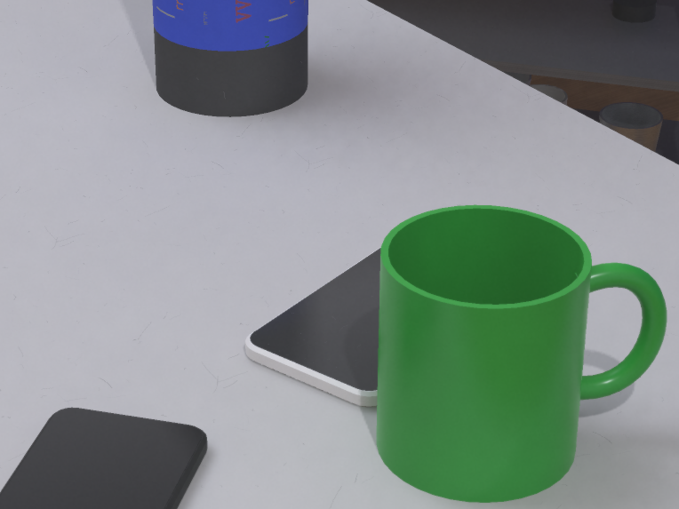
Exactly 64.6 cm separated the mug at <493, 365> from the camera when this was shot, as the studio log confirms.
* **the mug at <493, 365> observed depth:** 64.6 cm
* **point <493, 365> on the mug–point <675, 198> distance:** 26.4 cm
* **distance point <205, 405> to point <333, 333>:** 6.5 cm
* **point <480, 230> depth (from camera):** 70.2 cm
